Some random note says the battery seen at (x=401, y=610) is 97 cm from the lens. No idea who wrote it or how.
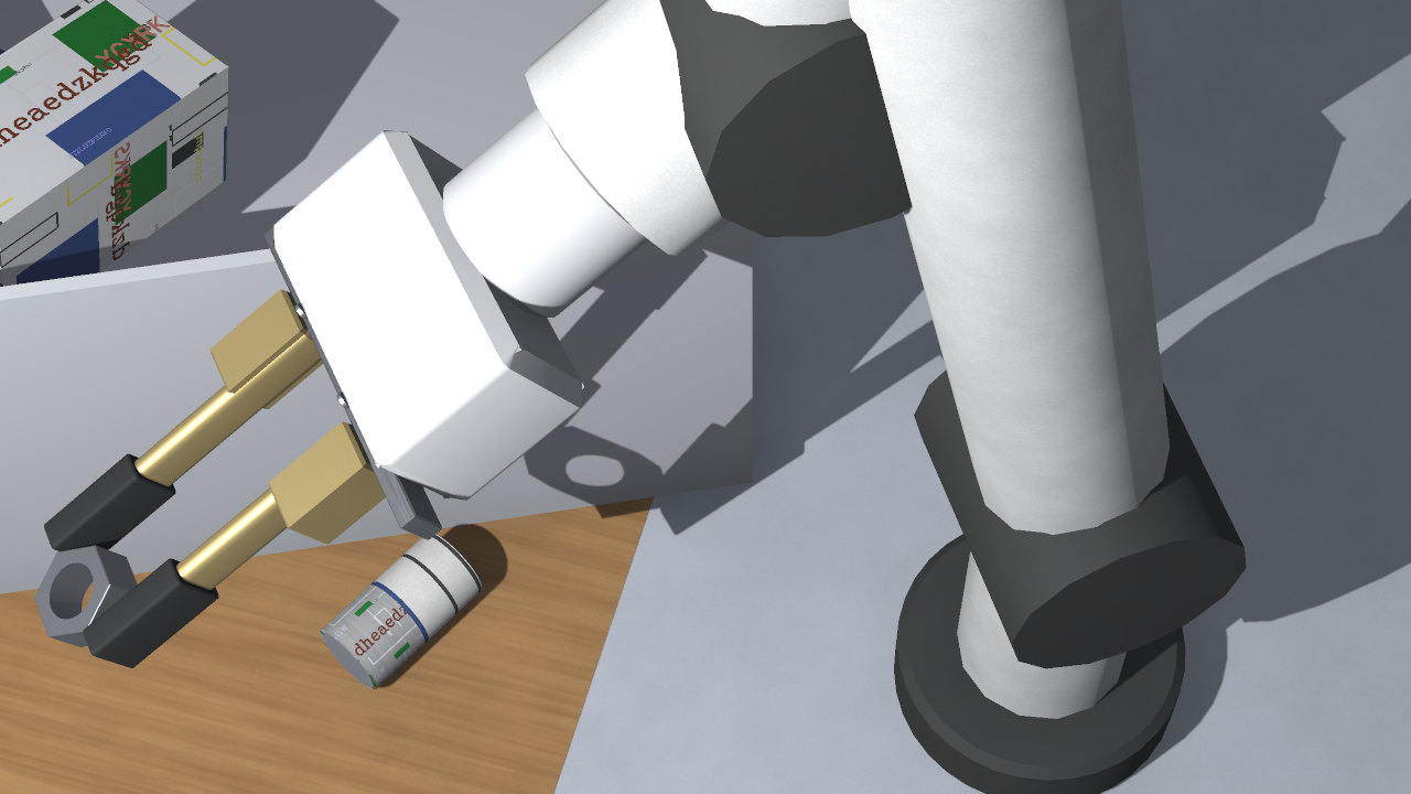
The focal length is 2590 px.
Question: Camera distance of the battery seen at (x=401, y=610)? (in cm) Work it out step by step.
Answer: Physical size ≈ 3.2 cm
Opposite edges: (374, 580), (428, 639)
Size in the image = √((428 − 374)² + (639 − 580)²) = 80 px
Depth = focal length × physical size ÷ size in the image = 2590 × 3.2 ÷ 80 = 103.6 cm
